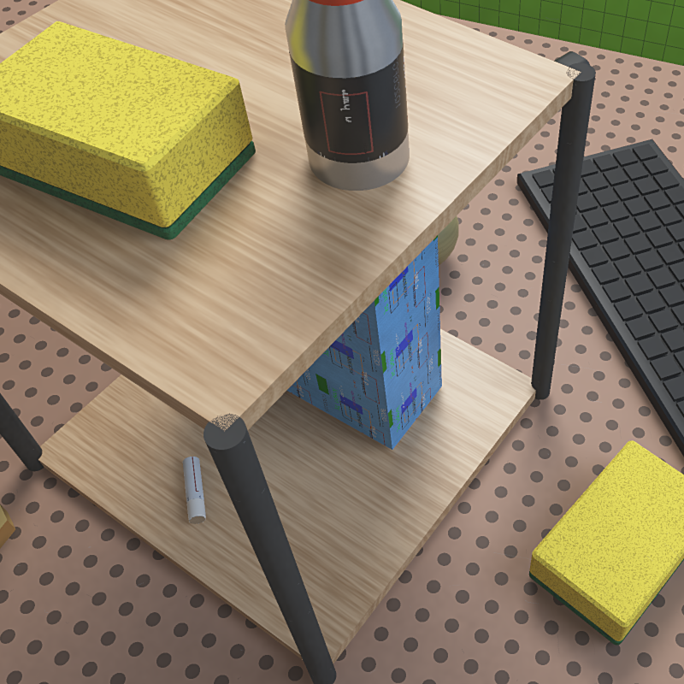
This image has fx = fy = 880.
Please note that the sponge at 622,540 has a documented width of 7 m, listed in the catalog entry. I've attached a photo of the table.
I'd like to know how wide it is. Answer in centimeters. I think there's been a mix-up: it looks like 7 cm, not 7 m.
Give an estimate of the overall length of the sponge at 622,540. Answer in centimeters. around 10.9 cm
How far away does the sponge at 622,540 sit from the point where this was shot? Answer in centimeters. around 52.2 cm
